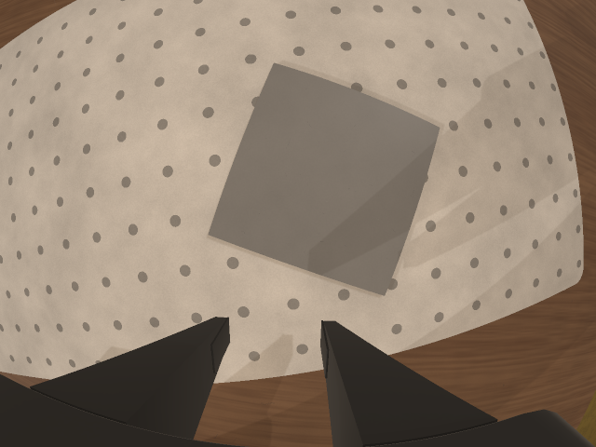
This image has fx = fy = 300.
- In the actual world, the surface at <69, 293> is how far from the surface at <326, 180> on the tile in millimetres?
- Roughly 185 mm.
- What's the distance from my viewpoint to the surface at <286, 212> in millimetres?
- Roughly 159 mm.
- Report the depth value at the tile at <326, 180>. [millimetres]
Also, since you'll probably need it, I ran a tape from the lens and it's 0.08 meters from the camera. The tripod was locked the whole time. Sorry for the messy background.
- 80 mm.
